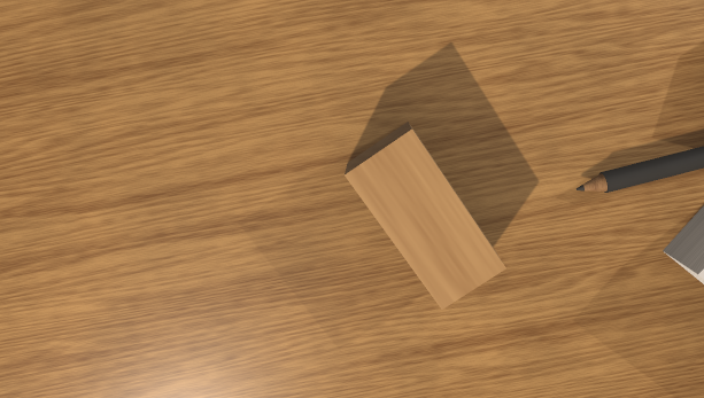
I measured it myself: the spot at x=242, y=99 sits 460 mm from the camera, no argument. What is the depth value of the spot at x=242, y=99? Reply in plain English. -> I'll go with the given 460 mm.
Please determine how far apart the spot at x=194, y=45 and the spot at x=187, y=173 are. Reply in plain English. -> I get 106 mm.
